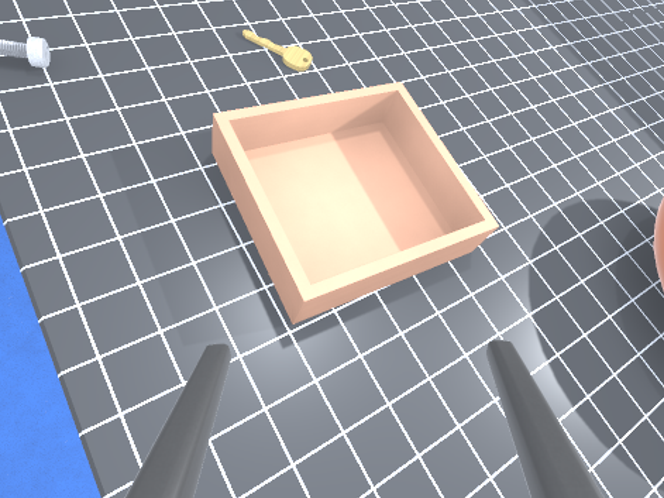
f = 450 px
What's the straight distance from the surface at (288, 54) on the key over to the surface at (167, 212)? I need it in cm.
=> 14.7 cm
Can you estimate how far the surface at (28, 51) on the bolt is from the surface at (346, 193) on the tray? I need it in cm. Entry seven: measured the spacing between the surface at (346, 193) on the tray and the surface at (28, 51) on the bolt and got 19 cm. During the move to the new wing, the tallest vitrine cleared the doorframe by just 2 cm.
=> 19 cm
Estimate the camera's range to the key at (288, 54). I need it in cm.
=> 31.5 cm
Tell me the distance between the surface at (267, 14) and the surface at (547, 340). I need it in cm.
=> 29.6 cm
